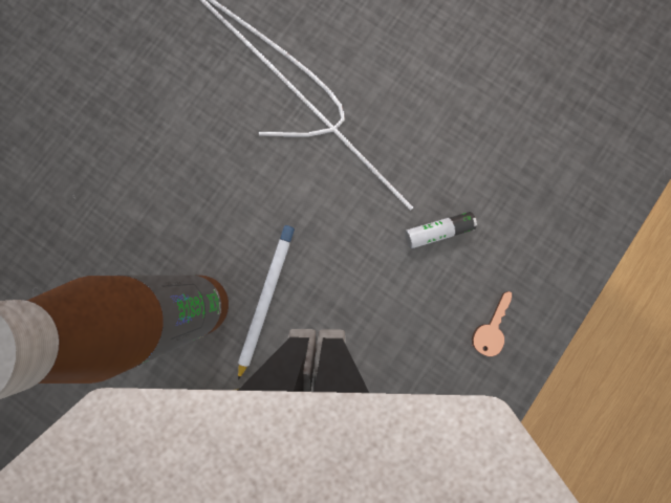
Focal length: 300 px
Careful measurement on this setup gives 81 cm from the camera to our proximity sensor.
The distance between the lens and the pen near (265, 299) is 22 cm.
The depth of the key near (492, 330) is 22 cm.
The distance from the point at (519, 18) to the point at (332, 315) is 28 cm.
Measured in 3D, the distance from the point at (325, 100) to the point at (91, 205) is 20 cm.
